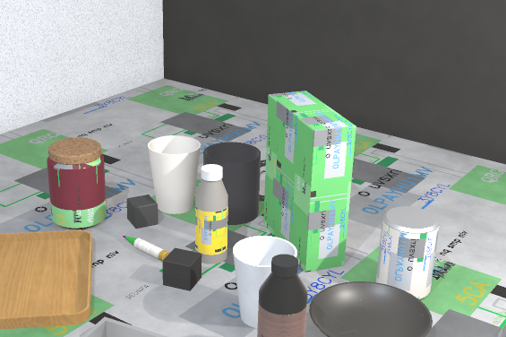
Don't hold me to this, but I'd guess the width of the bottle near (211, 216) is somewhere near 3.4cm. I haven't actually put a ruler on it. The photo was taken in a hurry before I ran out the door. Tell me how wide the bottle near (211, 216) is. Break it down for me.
Distance from the camera ≈ 114.7 cm
Endpoints: (195, 214), (227, 214)
Apparent size = 227 - 195 = 32 px
Focal length ≈ 820 px
Actual size = distance from the camera × apparent size / focal length = 114.7 × 32 / 820 = 4.5 cm
